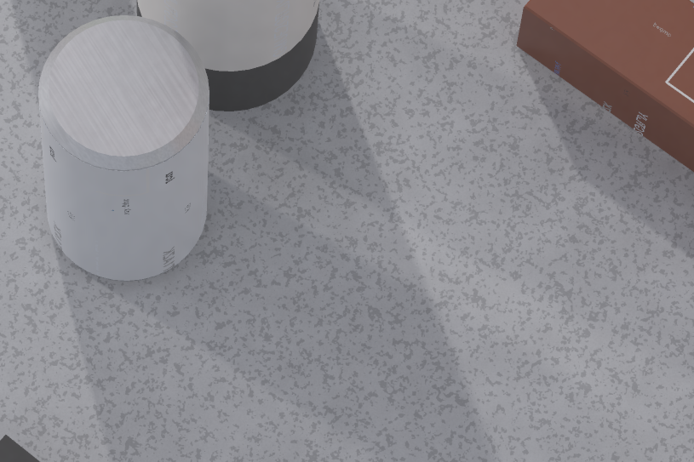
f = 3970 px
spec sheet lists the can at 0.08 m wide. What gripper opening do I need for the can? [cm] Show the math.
Actual span ≈ 8.0 cm (given)
So the width is 8.0 cm.
